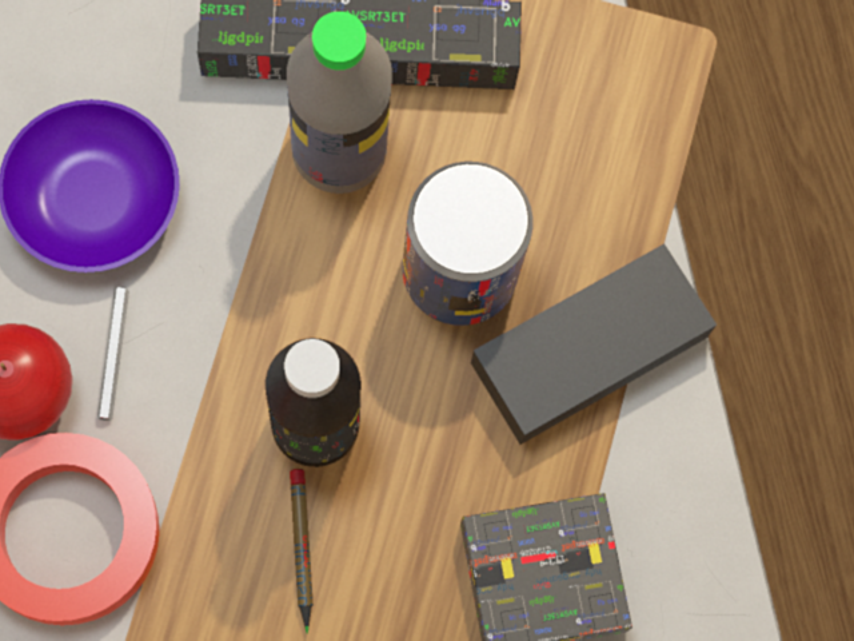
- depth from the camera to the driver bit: 1.26 metres
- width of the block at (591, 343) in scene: 0.06 metres
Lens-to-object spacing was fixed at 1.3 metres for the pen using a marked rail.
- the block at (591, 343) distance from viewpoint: 1.31 metres
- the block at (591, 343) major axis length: 0.15 metres
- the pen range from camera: 1.3 metres
